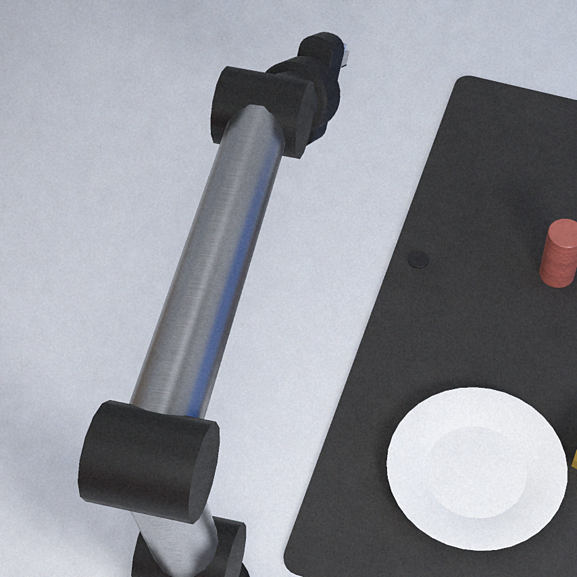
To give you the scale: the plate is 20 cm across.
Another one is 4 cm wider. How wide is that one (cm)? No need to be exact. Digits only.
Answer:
24
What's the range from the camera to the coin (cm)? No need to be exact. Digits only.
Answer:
156
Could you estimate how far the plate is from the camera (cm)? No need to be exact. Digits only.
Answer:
139
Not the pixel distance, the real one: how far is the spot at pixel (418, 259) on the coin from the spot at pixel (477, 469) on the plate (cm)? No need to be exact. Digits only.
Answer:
30
